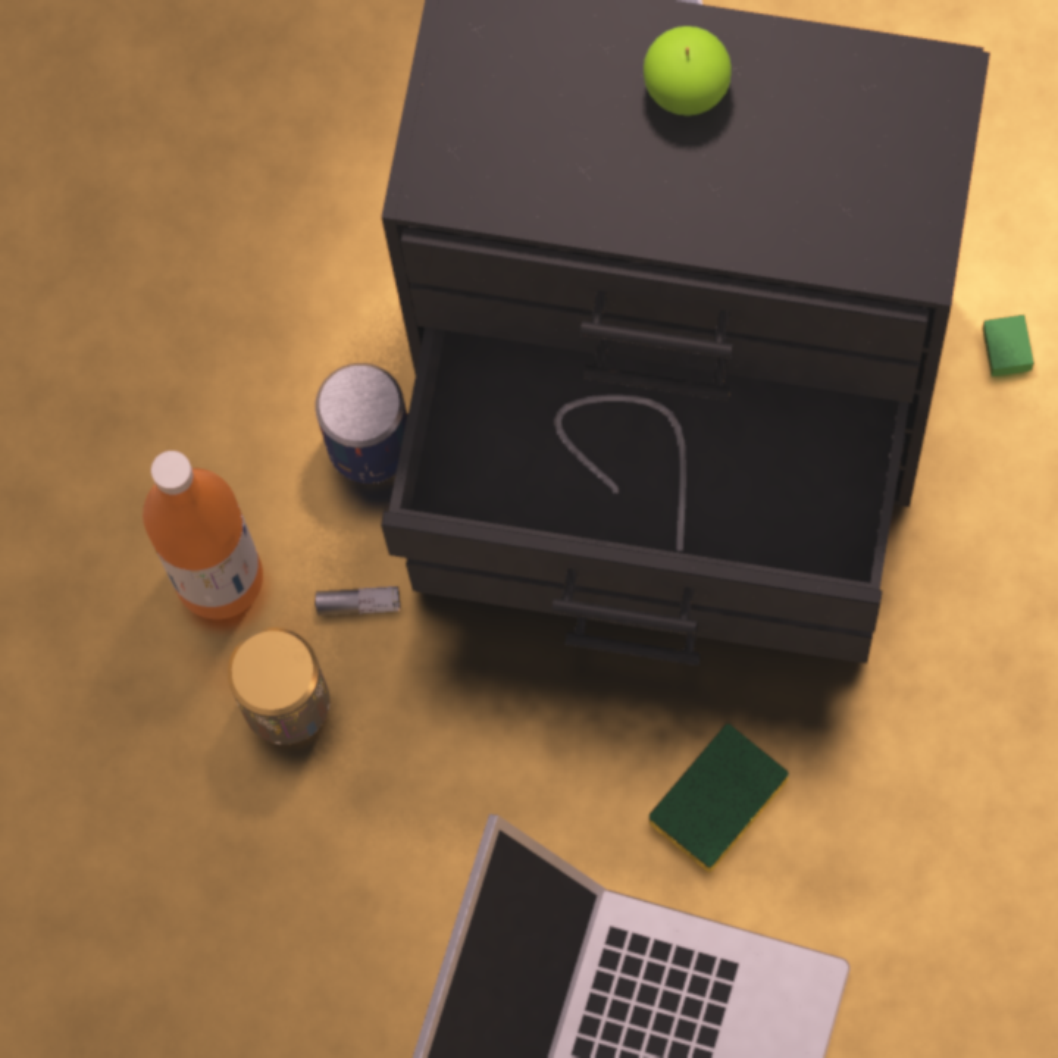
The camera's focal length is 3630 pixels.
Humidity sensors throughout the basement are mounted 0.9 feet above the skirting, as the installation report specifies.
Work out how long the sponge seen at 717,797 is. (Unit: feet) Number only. 0.4
